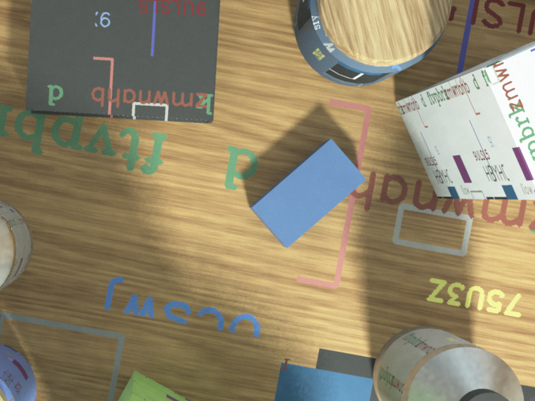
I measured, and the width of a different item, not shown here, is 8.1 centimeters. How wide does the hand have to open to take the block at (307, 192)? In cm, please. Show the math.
Distance from the camera ≈ 73.4 cm
Edges: (289, 172), (325, 214)
Apparent size = √((325 − 289)² + (214 − 172)²) = 55 px
Focal length ≈ 1160 px
True size = distance from the camera × apparent size ÷ focal length = 73.4 × 55 ÷ 1160 = 3.5 cm
